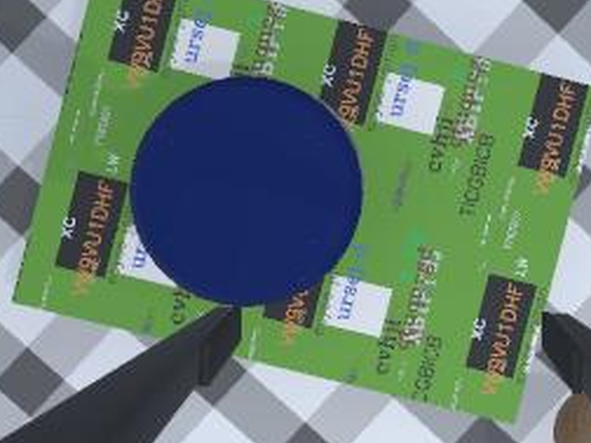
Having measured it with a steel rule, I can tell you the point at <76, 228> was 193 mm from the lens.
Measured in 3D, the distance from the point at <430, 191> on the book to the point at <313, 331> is 56 mm.
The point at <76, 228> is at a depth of 193 mm.
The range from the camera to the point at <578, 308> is 189 mm.
